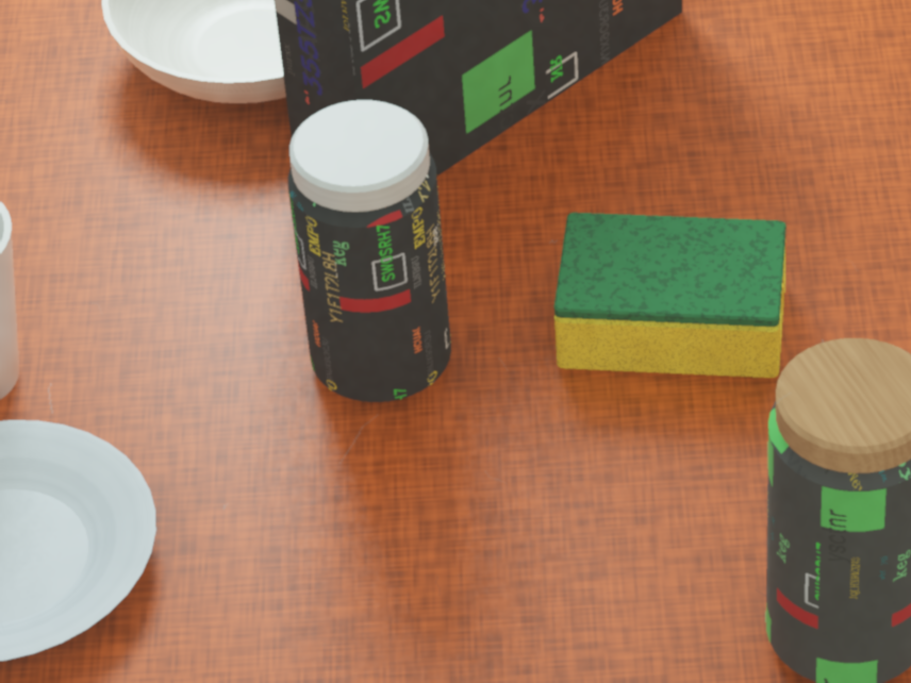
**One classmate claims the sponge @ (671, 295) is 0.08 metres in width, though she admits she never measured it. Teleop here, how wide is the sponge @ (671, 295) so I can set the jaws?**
0.1 metres.

